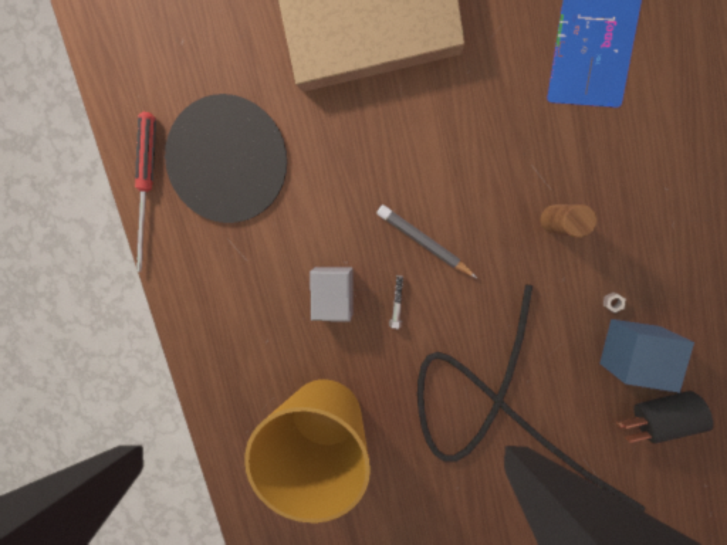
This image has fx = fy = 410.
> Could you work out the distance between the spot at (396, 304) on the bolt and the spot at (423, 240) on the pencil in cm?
5.7cm
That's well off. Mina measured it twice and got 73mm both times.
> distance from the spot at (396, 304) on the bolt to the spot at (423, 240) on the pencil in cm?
7.3cm
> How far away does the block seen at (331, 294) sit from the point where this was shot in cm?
41.4cm
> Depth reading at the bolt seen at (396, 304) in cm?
43.3cm
